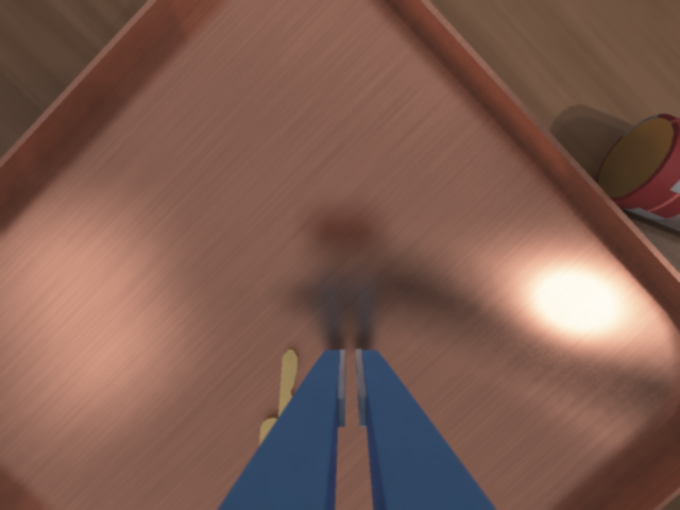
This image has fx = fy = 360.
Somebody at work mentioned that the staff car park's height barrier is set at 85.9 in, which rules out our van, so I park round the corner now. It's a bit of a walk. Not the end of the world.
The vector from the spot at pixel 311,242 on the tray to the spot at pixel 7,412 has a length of 5.9 in.
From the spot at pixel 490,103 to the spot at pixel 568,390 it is 4.8 in.
